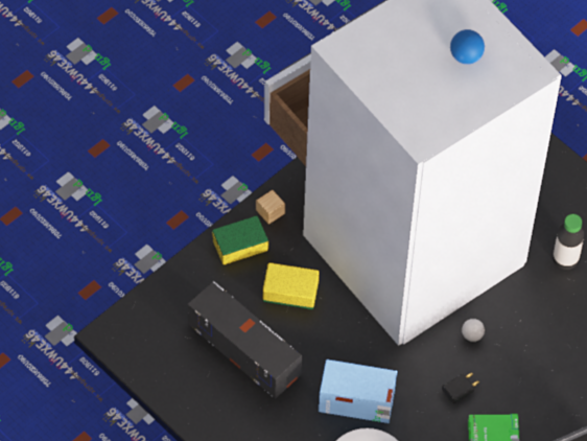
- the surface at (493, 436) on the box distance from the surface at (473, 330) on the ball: 21 cm
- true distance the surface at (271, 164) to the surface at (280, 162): 2 cm
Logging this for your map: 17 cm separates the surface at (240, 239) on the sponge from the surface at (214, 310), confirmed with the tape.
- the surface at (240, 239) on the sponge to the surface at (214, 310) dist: 17 cm
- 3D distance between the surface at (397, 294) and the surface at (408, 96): 43 cm
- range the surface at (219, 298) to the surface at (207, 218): 94 cm
